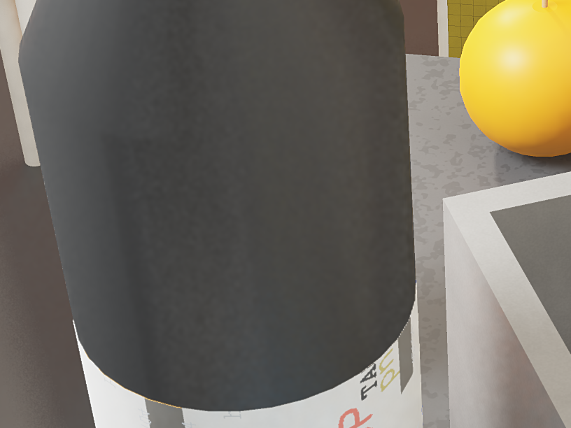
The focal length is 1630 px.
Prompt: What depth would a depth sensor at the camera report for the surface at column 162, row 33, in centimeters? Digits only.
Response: 33.4

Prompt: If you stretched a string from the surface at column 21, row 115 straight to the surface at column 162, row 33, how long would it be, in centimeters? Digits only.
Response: 156.5

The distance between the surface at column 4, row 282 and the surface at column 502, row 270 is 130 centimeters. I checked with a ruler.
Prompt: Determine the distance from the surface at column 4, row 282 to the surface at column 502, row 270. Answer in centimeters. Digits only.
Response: 130

